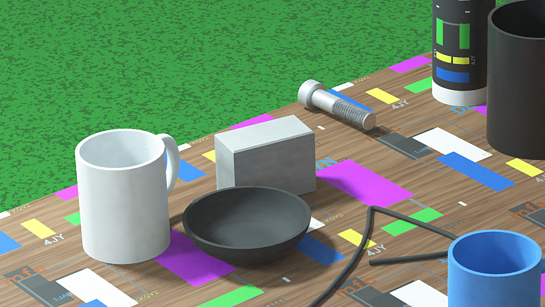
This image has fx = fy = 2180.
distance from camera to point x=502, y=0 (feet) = 12.1
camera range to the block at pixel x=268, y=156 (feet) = 5.7
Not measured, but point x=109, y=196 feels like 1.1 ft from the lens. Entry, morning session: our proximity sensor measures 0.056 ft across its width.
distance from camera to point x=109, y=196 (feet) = 5.5
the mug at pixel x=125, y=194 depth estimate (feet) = 5.5
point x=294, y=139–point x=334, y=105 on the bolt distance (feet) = 0.5
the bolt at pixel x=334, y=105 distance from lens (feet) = 6.2
